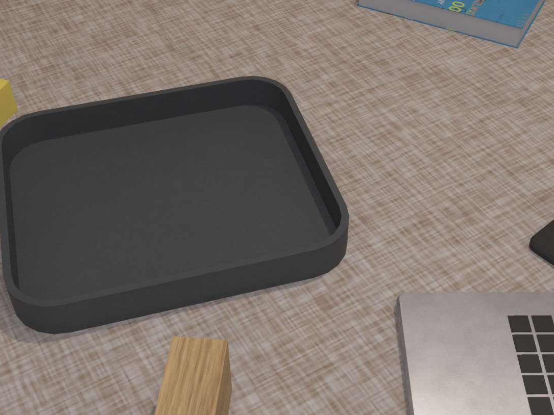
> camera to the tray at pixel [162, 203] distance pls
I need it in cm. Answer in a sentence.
The camera sees the tray at pixel [162, 203] at a depth of 78 centimeters.
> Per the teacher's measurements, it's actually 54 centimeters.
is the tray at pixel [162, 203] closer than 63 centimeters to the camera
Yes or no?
yes
